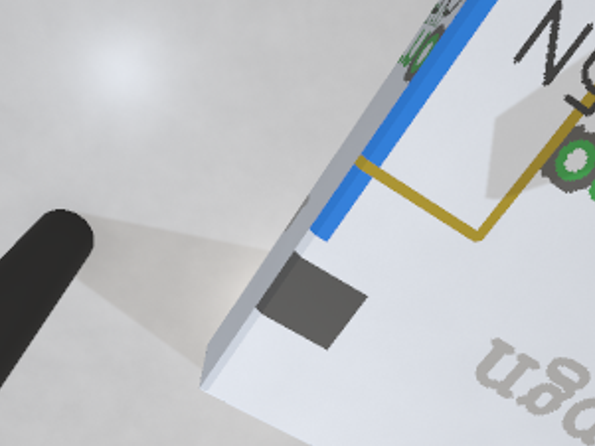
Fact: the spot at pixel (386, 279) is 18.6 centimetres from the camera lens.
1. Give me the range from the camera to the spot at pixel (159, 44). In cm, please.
roughly 96.3 centimetres
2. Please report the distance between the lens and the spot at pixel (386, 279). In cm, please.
18.6 centimetres
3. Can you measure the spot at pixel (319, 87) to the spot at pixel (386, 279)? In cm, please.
roughly 82.8 centimetres
